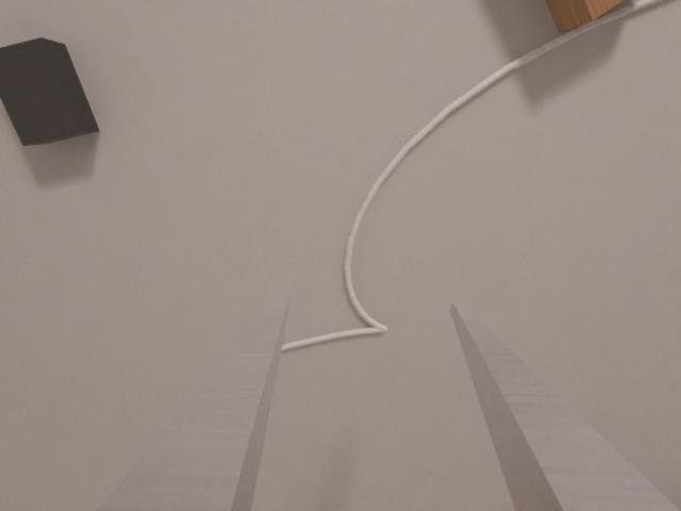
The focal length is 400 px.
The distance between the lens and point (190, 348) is 29 centimeters.
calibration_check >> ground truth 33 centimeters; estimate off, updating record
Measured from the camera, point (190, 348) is 33 centimeters away.
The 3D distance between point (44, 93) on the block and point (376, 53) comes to 21 centimeters.
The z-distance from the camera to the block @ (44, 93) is 24 centimeters.
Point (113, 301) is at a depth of 31 centimeters.
